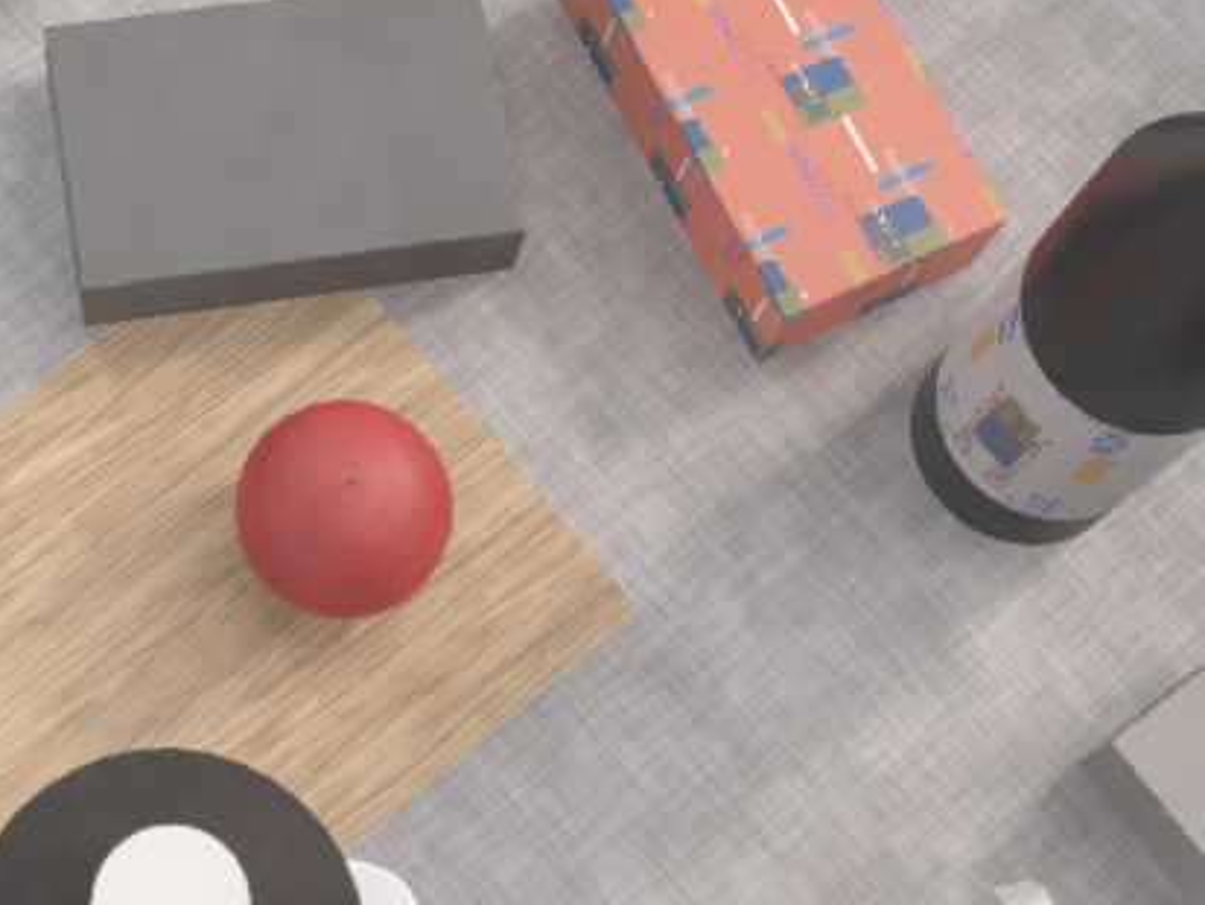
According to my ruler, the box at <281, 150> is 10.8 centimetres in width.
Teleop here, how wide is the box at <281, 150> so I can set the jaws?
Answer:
10.8 centimetres
